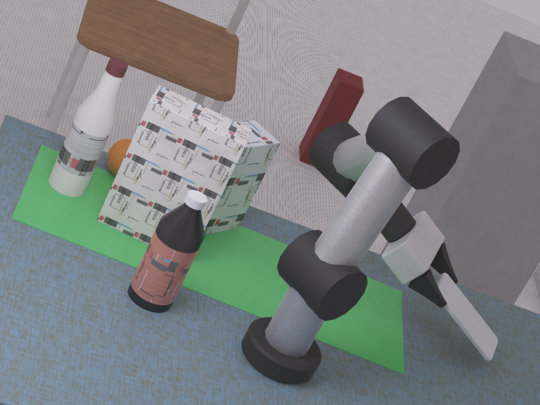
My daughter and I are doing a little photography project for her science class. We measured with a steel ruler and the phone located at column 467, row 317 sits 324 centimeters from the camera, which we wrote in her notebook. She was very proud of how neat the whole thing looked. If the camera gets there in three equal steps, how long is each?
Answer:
108 centimeters
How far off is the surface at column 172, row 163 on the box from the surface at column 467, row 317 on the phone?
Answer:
71 centimeters
